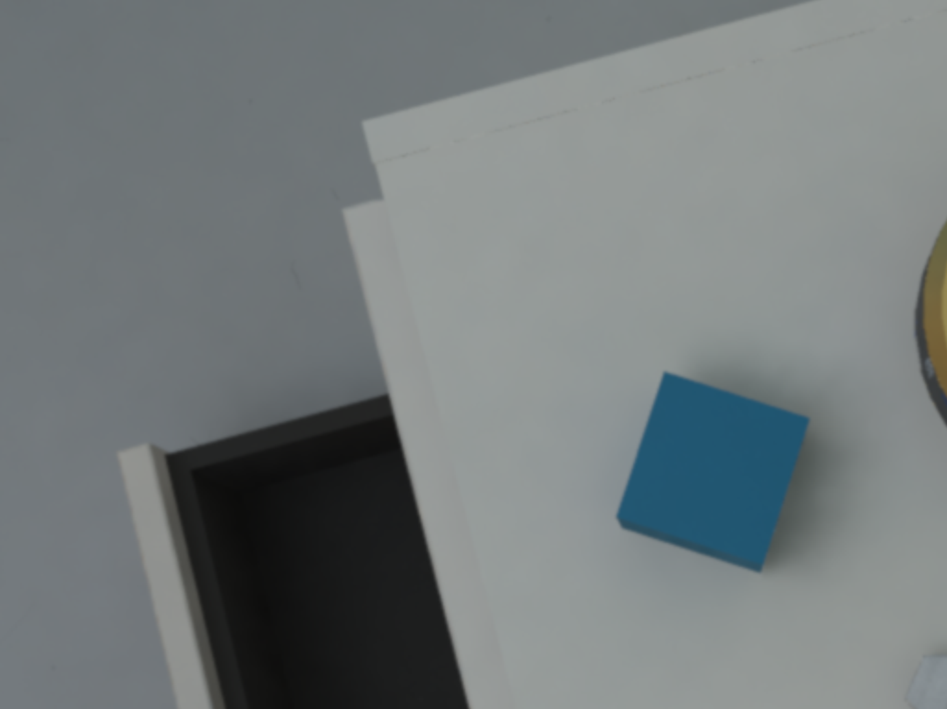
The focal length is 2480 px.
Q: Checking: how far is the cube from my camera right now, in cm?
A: about 56.5cm
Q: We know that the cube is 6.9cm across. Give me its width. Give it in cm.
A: 6.9cm
